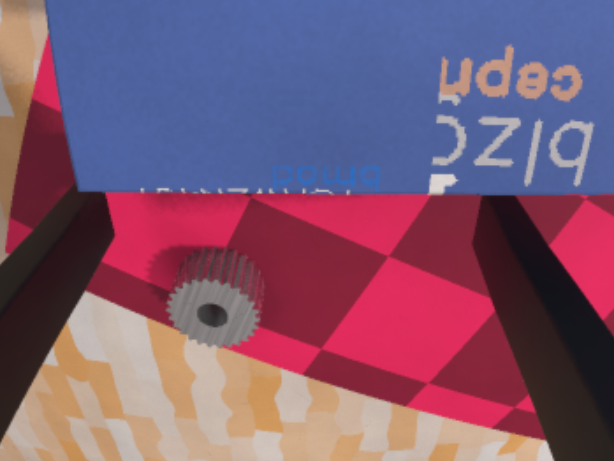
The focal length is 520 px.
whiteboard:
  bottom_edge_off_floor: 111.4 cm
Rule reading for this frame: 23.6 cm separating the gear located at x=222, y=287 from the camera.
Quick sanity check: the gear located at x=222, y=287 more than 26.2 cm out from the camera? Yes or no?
No.
